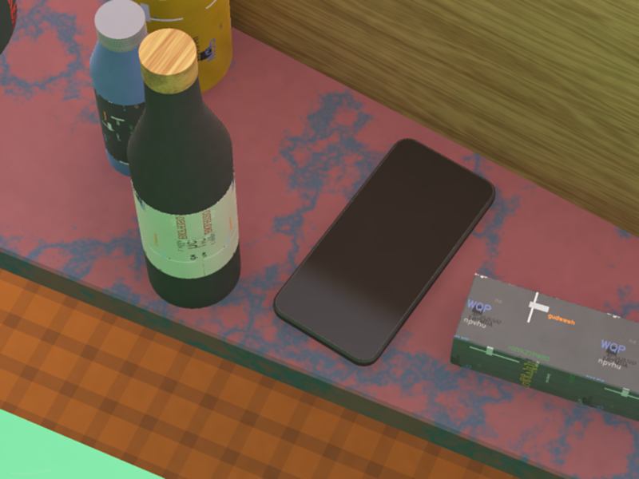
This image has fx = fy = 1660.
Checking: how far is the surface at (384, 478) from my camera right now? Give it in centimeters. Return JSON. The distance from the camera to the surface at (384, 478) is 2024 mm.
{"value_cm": 202.4}
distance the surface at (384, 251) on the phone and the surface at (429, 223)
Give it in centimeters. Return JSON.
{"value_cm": 4.3}
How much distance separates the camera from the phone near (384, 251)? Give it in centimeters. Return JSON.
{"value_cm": 125.2}
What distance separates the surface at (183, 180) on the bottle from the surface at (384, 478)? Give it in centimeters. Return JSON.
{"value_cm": 100.6}
